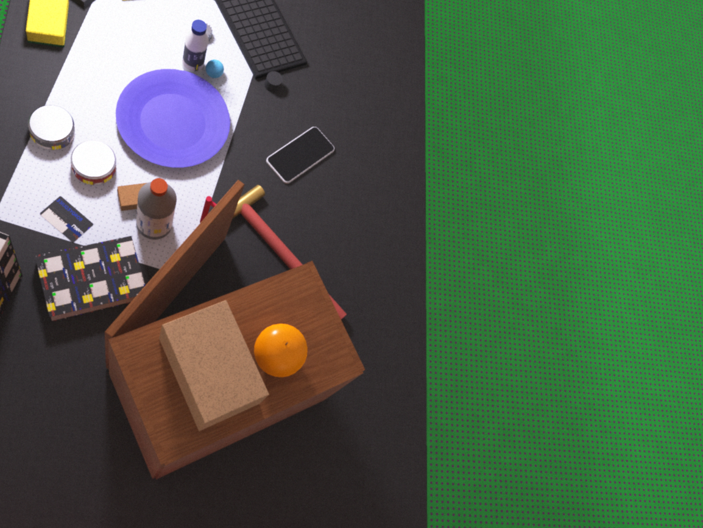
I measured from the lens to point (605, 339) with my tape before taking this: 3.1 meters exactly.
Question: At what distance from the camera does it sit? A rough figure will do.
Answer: 3.1 meters

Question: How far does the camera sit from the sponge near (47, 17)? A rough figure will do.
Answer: roughly 1.9 meters

